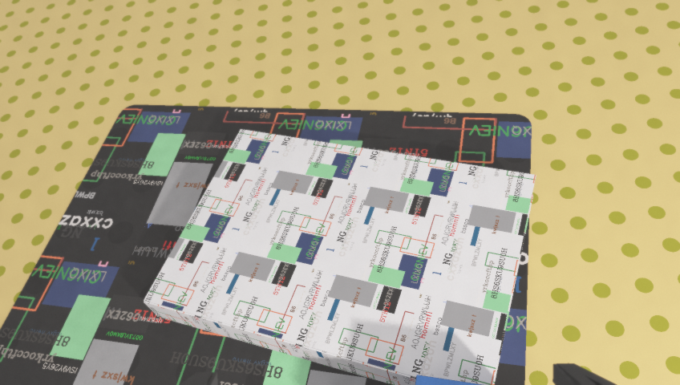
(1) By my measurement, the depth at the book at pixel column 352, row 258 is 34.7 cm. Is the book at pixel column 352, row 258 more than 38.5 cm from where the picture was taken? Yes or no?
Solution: no
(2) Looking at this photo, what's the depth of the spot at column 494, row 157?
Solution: 39.9 cm
